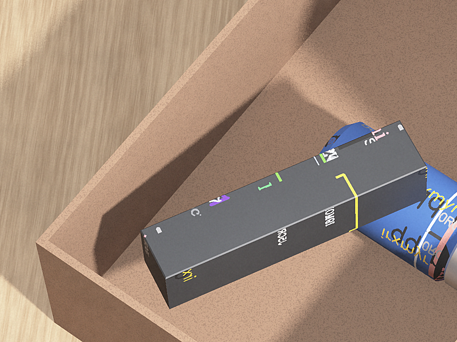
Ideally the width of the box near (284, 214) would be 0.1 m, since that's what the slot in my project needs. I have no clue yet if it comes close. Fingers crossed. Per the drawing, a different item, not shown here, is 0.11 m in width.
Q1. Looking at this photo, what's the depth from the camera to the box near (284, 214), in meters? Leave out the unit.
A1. 1.82

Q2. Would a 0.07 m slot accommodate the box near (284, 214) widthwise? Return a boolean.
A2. True

